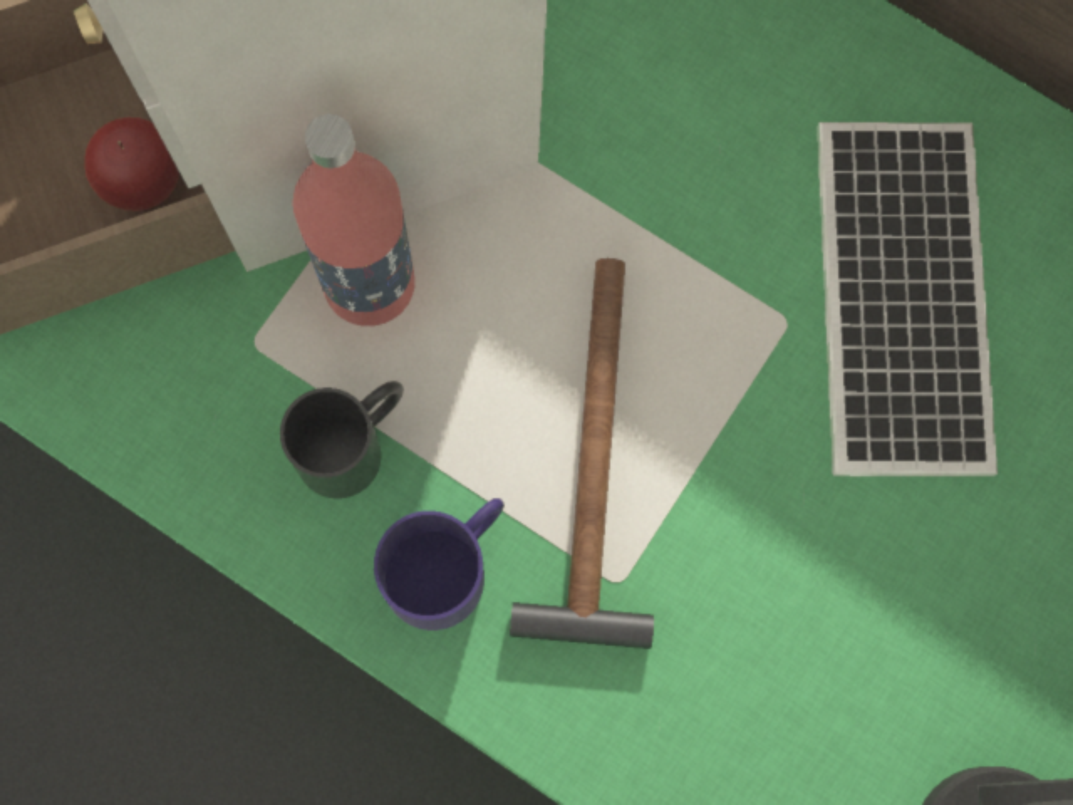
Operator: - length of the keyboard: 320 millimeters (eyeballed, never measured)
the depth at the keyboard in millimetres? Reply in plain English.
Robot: It's 1267 millimeters away.
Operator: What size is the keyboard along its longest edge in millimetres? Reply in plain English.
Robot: I'd put the keyboard at 301 millimeters.
